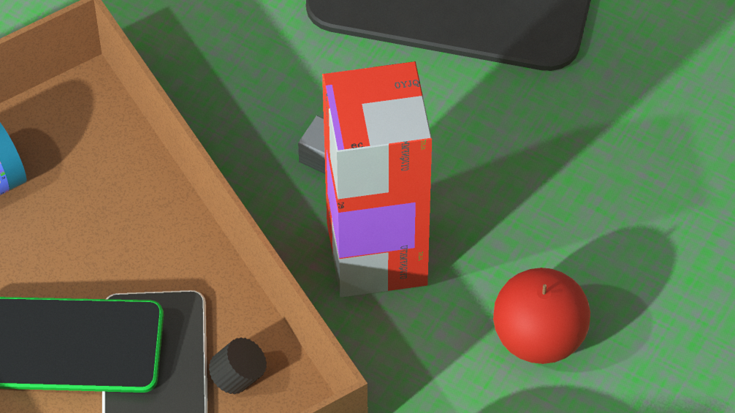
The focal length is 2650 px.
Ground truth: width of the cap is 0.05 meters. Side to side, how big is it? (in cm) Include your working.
Actual size = 5.0 cm (from the question)
Answer: 5.0 cm
